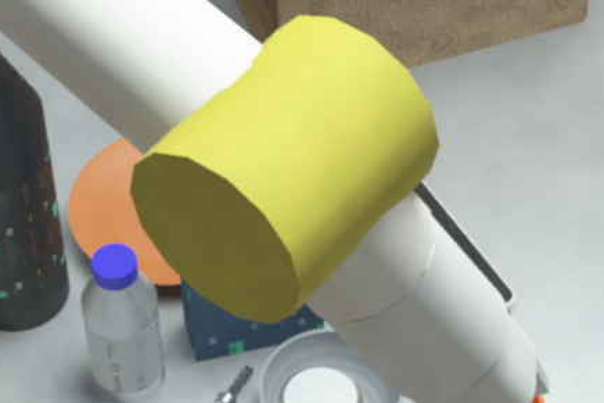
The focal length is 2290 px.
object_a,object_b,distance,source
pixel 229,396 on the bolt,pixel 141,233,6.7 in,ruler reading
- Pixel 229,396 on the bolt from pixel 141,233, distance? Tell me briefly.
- 6.7 in
